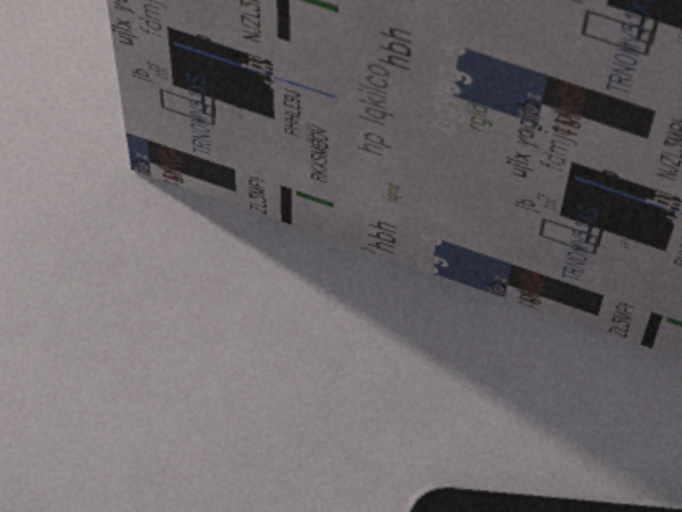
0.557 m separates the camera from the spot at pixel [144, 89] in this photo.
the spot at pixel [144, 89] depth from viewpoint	0.557 m
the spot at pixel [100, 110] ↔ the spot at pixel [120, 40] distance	0.071 m
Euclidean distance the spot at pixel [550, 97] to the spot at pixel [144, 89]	0.111 m
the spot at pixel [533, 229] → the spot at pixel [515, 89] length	0.063 m
